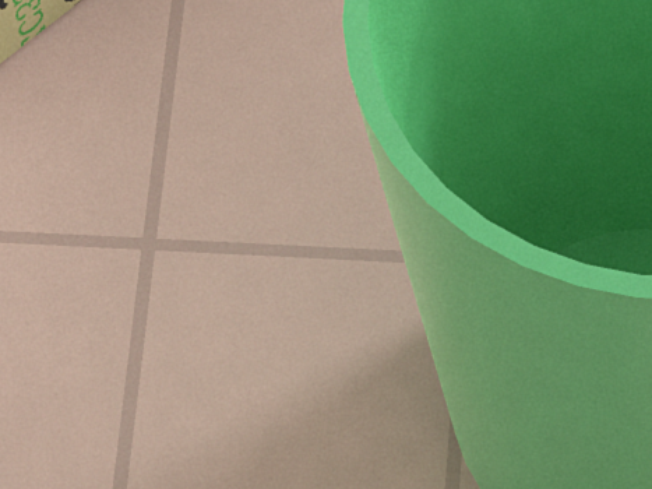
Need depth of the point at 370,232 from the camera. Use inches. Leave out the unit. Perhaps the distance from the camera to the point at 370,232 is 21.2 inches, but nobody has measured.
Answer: 22.2
